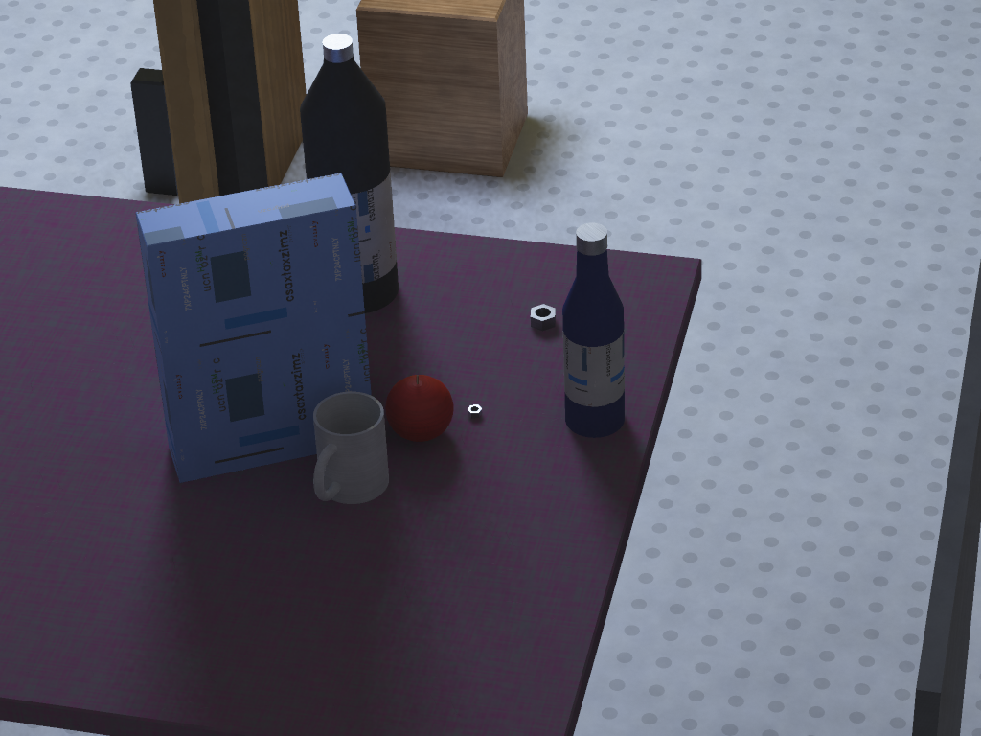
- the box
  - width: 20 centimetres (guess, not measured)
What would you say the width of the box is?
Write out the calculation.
Distance ≈ 263.5 cm
Edges: (154, 343), (364, 313)
Size in the image = √((364 - 154)² + (343 - 313)²) = 212 px
Focal length ≈ 2750 px
Physical size = distance × size in the image / focal length = 263.5 × 212 / 2750 = 20.3 cm
